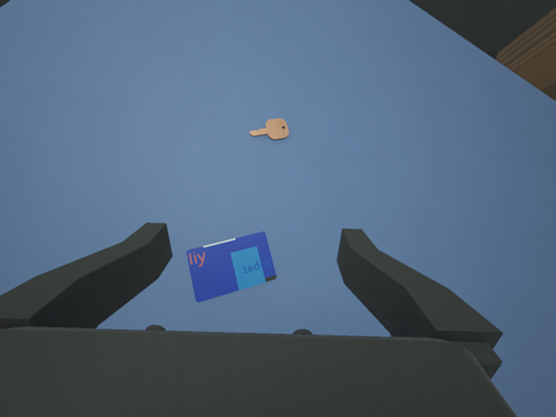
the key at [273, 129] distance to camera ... 30 cm
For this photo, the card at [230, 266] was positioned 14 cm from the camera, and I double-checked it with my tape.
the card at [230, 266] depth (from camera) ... 14 cm
